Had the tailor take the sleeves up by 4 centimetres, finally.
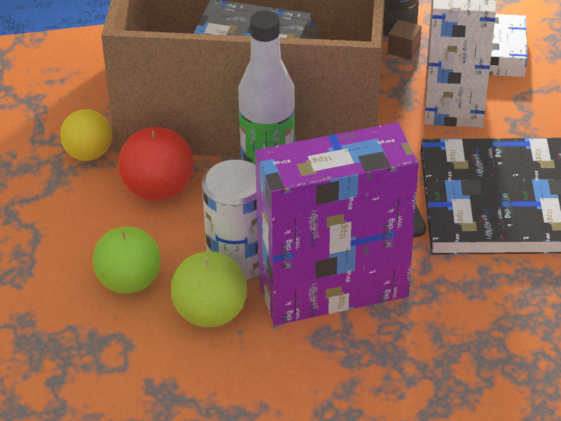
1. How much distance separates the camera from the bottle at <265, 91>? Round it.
154 centimetres
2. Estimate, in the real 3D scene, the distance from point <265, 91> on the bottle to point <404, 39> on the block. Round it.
32 centimetres
